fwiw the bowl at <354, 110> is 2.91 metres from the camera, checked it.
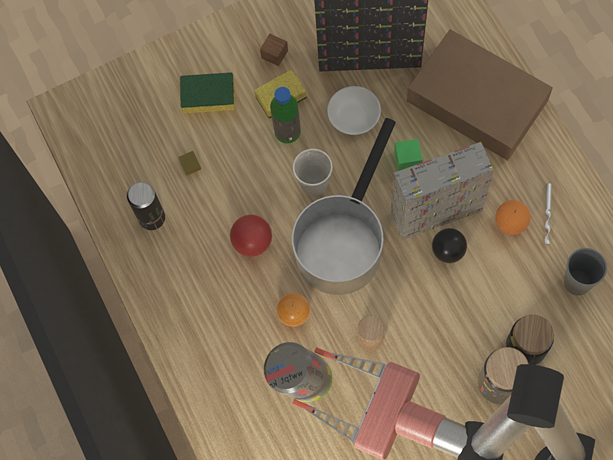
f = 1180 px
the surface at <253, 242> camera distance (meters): 2.73
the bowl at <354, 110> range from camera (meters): 2.91
